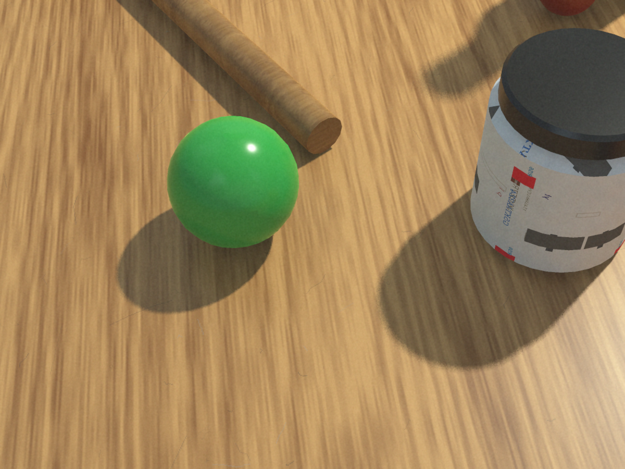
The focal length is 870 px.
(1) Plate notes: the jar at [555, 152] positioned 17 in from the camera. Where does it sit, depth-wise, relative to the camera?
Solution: 17 in.
